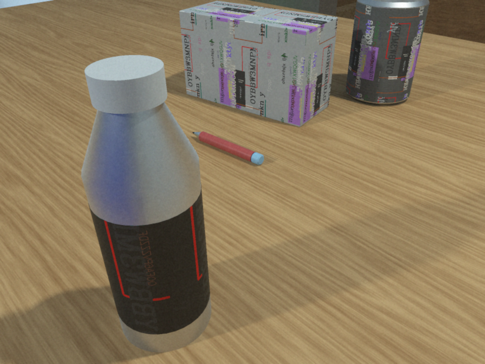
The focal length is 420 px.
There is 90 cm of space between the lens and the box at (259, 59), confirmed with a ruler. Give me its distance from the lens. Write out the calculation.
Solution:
Depth = 90.0 cm, as given
There's nothing to calculate: the depth is 90.0 cm.
